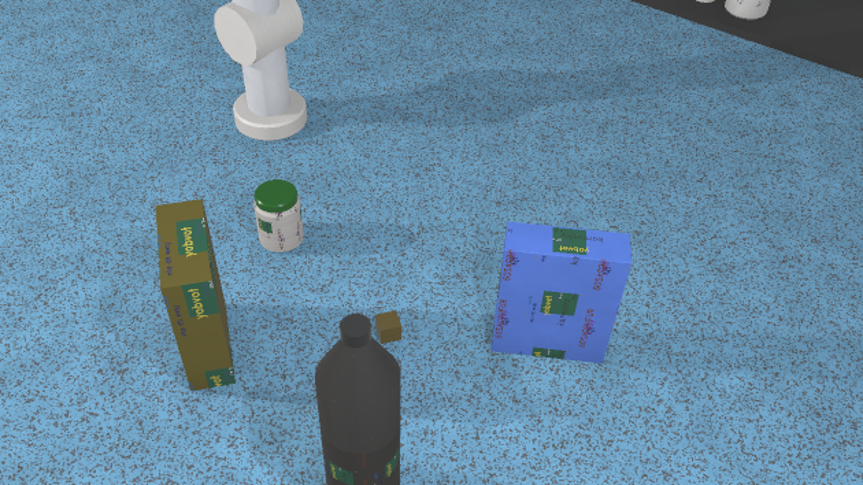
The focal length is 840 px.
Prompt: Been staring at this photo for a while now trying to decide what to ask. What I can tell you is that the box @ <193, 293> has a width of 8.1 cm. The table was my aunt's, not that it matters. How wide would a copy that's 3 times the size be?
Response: 24.3 cm

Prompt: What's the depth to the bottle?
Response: 102.4 cm

